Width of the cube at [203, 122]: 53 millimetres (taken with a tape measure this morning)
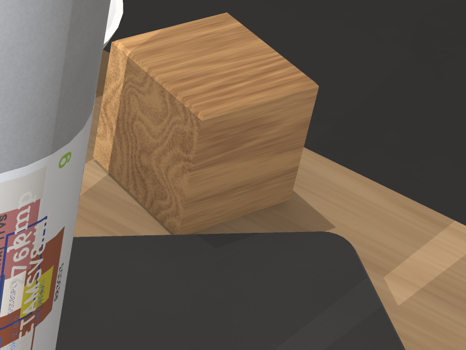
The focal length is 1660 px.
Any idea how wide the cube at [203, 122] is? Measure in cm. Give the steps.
Actual span = 5.3 cm (from the question)
So the width is 5.3 cm.
